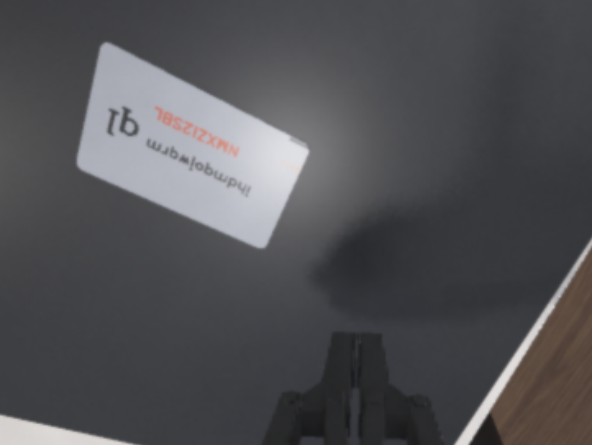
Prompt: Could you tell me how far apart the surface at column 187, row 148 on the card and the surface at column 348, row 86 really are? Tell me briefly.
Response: About 7.2 centimetres apart.

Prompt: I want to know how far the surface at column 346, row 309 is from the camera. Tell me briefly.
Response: 19.3 centimetres from the camera.

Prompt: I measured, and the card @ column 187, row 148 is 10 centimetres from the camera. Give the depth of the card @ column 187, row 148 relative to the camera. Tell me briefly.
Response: Based on your figure, 10 centimetres.

